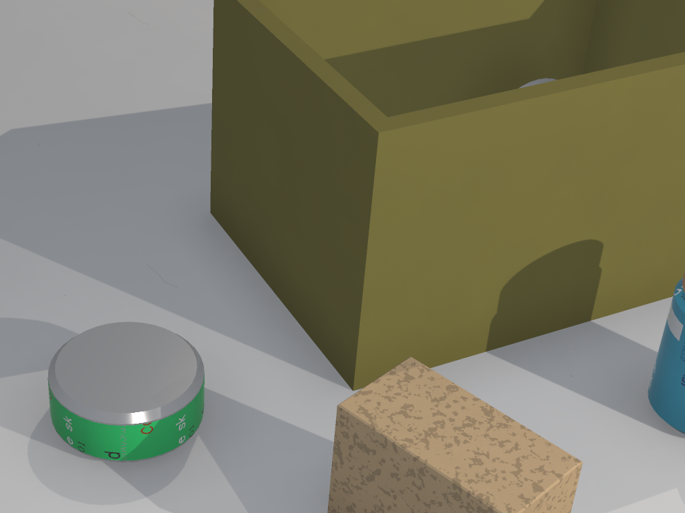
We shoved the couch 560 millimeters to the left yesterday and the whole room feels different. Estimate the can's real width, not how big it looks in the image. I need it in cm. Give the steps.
Depth ≈ 72.5 cm
Endpoints: (49, 392), (204, 392)
Apparent span = 204 - 49 = 155 px
Focal length ≈ 1360 px
True span = depth × apparent span / focal length = 72.5 × 155 / 1360 = 8.3 cm
